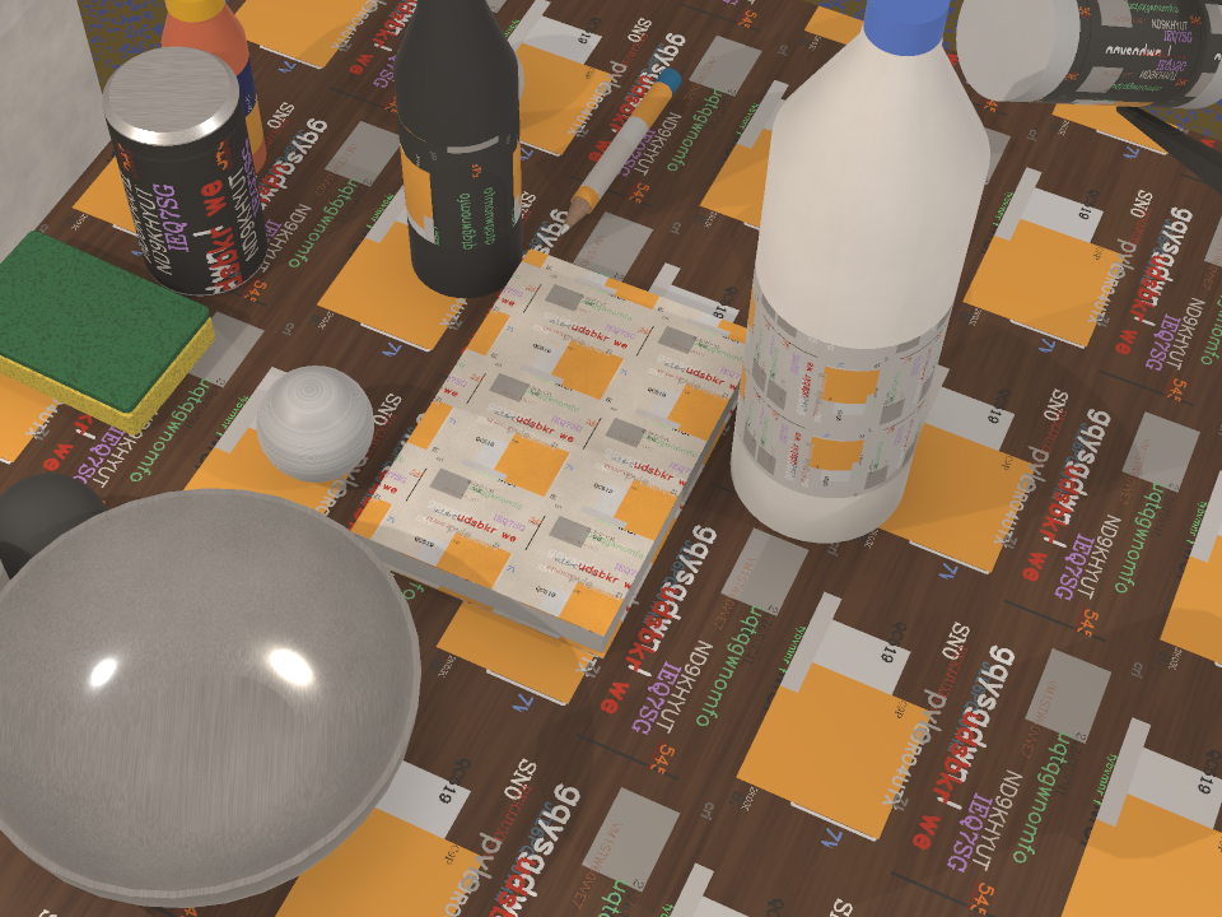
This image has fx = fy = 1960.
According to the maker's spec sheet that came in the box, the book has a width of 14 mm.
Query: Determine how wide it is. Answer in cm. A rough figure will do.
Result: Roughly 14 centimeters. The 14 mm figure must have the wrong number or unit.
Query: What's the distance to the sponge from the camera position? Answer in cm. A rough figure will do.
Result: 98 centimeters.
